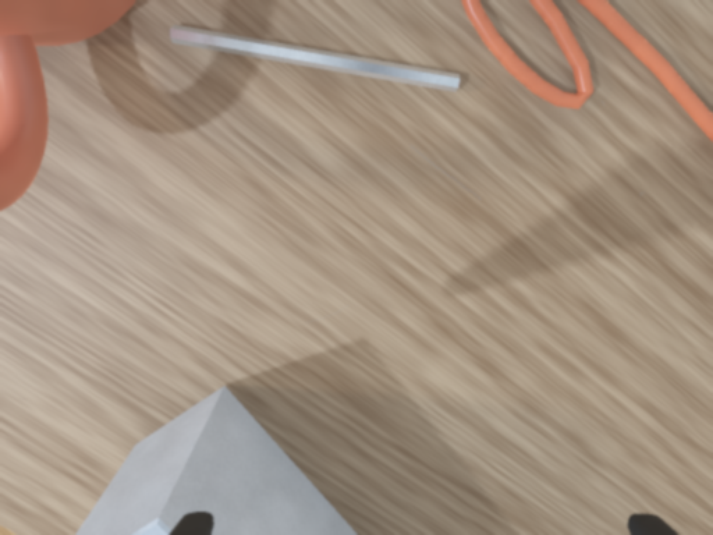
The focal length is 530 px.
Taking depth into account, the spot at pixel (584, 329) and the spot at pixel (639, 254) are 2.7 cm apart.
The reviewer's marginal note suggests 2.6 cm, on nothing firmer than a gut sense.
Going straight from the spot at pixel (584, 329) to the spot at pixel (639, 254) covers 2.7 cm.
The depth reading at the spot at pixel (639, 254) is 15.5 cm.
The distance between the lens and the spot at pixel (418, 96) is 14.3 cm.
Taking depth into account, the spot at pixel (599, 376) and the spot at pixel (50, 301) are 17.2 cm apart.
